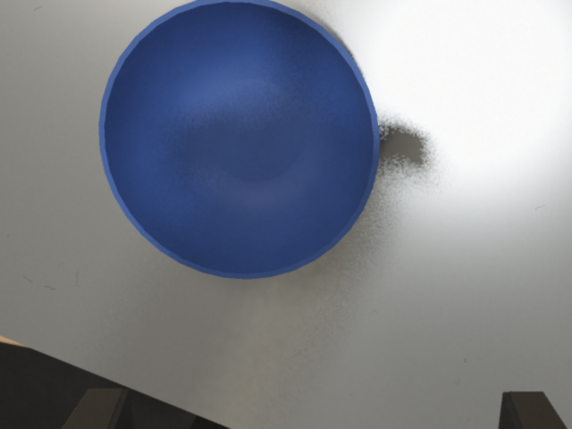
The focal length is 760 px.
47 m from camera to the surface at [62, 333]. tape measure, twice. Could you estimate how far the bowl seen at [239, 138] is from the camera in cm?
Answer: Its depth is about 42.1cm.
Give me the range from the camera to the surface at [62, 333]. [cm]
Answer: About 47.4cm, going by the photo. Is 47 m a typo?
